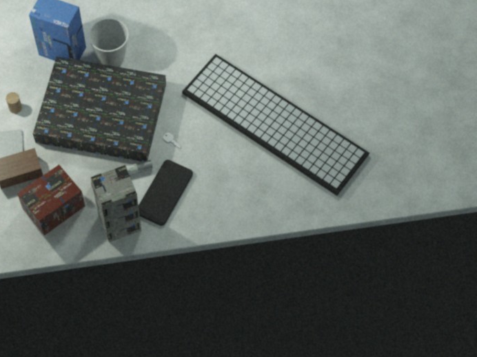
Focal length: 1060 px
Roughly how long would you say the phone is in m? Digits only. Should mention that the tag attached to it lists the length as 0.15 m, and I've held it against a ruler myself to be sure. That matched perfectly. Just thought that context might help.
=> 0.15
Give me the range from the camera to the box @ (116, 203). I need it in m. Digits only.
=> 2.15
